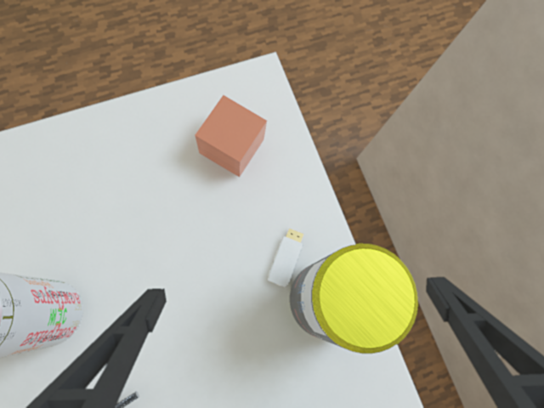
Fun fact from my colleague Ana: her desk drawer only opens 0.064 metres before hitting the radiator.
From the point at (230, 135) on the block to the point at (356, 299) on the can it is 0.174 metres.
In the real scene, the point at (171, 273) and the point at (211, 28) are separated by 0.91 metres, point to point.
